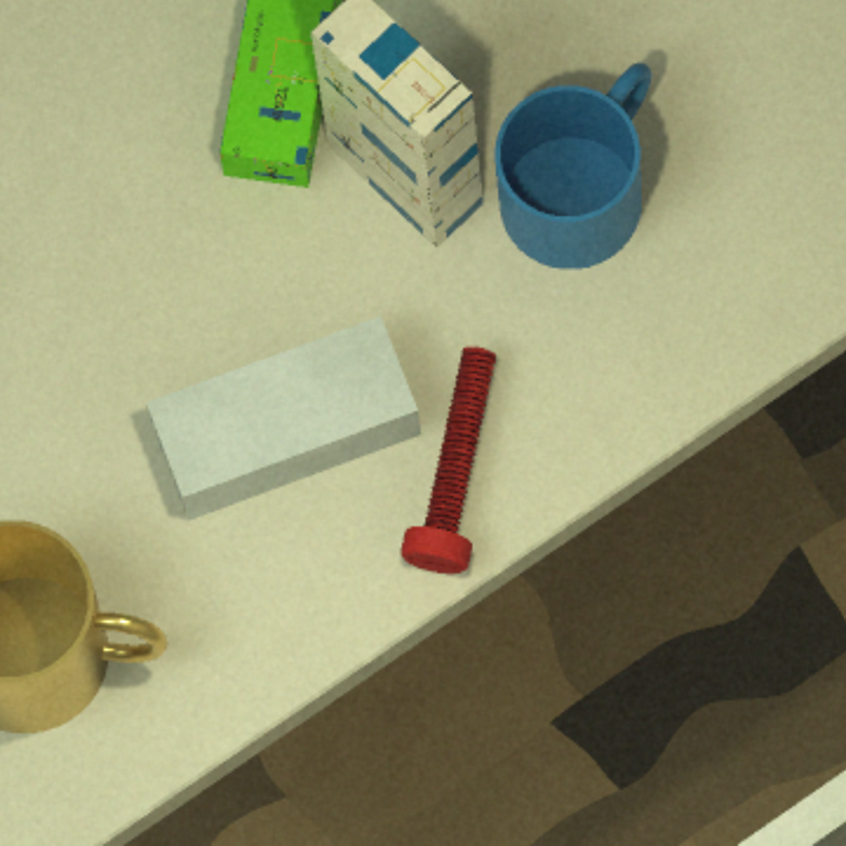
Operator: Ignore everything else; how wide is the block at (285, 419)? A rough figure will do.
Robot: Maybe 7 centimetres.
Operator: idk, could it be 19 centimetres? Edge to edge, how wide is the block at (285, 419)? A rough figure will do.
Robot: Probably around 7 centimetres.
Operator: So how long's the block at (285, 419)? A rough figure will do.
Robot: Around 14 centimetres, longest side.
